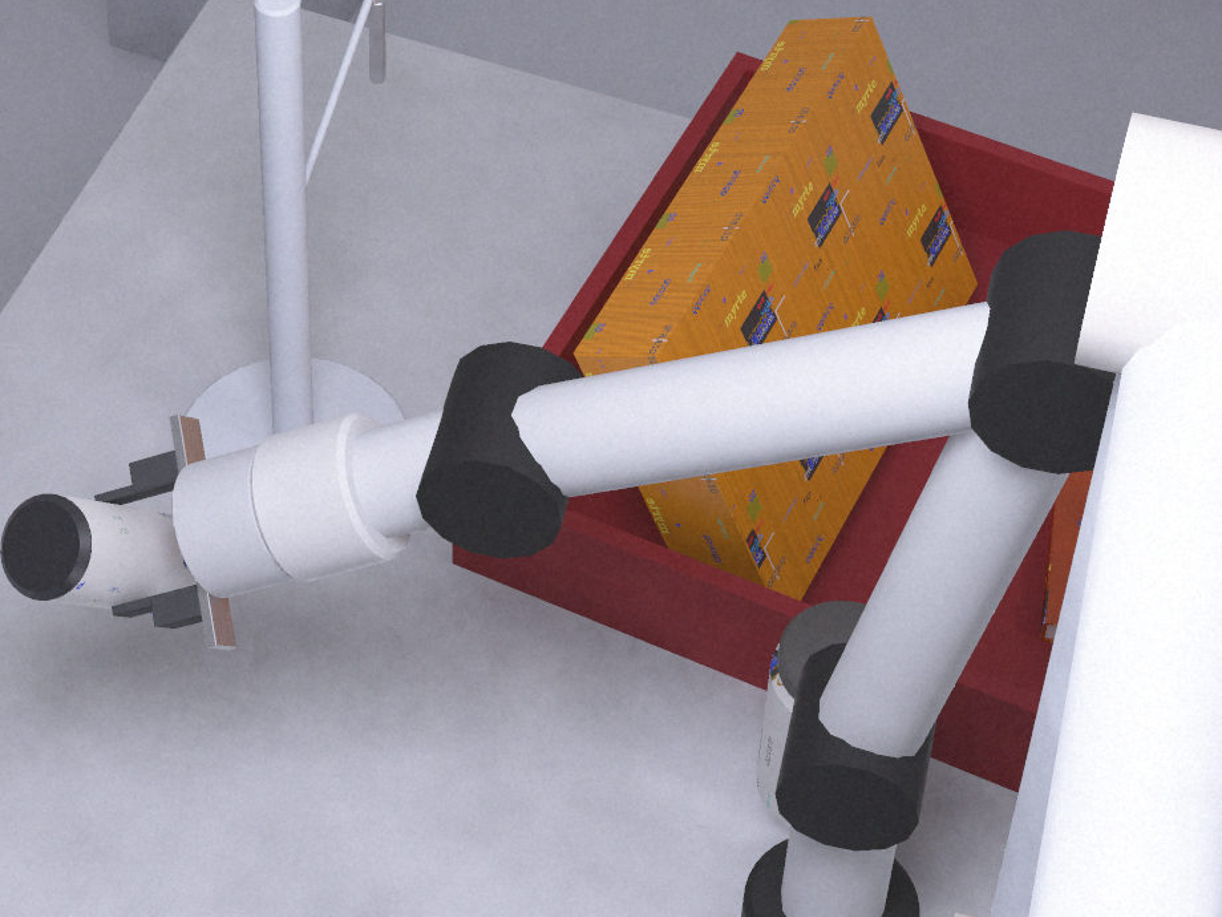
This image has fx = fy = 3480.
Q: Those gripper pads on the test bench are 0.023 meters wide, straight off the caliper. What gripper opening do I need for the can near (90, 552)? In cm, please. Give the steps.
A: Distance from the camera: about 172.9 cm
Opposite edges: (92, 606), (107, 502)
Span in pixels = sqrt((107 - 92)^2 + (606 - 502)^2) = 105 px
Physical span = distance from the camera * span in pixels / focal length = 172.9 * 105 / 3480 = 5.2 cm
